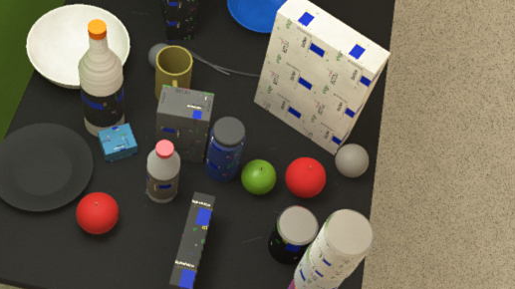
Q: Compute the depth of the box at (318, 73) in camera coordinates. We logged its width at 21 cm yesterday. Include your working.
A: Real span = 21.0 cm (given)
Endpoints: (269, 44), (364, 105)
Apparent span = √((364 - 269)² + (105 - 44)²) = 113 px
Focal length ≈ 710 px
Depth = focal length × real span / apparent span = 710 × 21.0 / 113 = 131.9 cm
